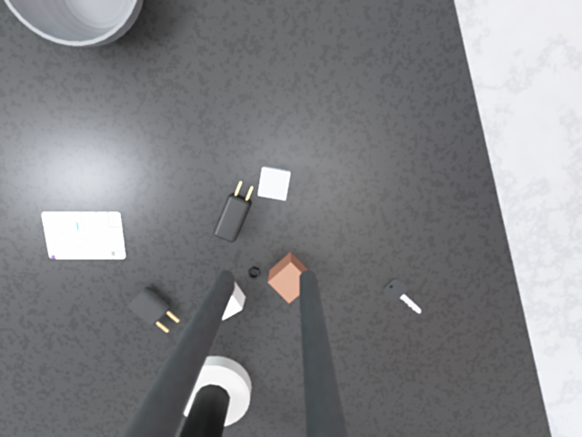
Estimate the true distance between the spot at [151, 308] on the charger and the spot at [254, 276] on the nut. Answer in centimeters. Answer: 12.3 centimeters.
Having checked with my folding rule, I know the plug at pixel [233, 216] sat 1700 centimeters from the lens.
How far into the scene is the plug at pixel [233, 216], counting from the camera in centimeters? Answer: It looks closer to 30.6 centimeters, so I'd double-check that 1700 centimeters.
